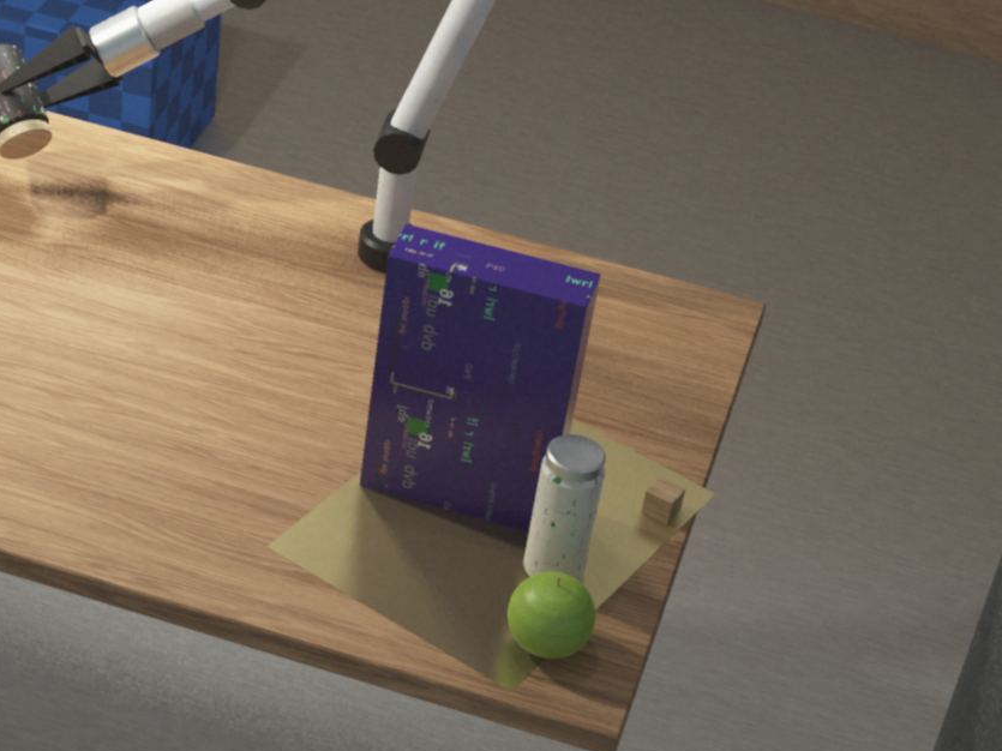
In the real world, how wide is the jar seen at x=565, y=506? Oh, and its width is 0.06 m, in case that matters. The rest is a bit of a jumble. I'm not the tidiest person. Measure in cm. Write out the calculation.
True size = 6.0 cm (your figure)
So the width is 6.0 cm.
